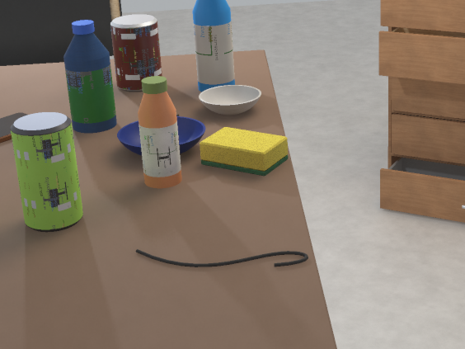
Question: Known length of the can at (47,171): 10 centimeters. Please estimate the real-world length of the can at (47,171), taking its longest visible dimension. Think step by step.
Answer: Real size ≈ 10.0 cm (from the question)
There's nothing to calculate: the length is 10.0 cm.
